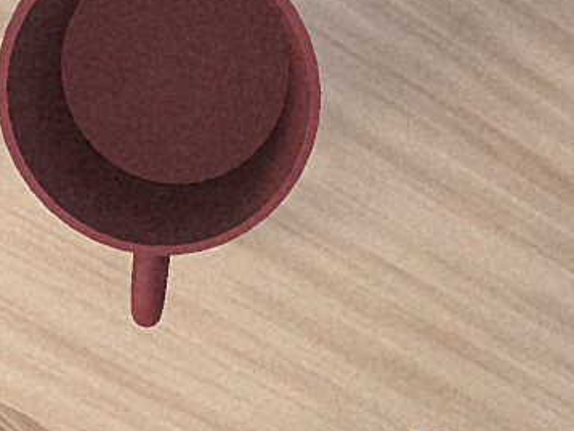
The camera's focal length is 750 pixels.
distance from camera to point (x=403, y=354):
318 mm
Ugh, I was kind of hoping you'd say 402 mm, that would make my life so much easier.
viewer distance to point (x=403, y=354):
318 mm
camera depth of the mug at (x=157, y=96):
275 mm
